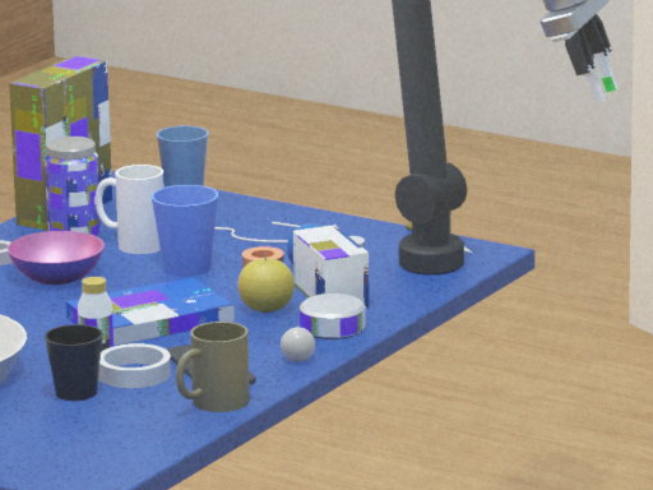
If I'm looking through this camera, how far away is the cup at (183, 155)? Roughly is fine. about 4.7 m
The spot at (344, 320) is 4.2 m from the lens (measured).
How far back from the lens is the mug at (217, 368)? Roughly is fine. about 4 m
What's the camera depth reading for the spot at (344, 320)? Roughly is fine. 4.2 m
